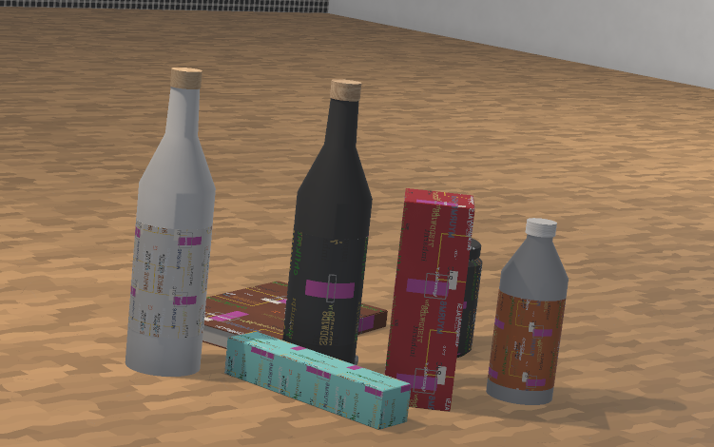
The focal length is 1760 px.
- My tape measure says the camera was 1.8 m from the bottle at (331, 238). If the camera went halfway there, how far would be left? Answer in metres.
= 0.9
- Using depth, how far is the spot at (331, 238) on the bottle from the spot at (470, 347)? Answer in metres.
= 0.3
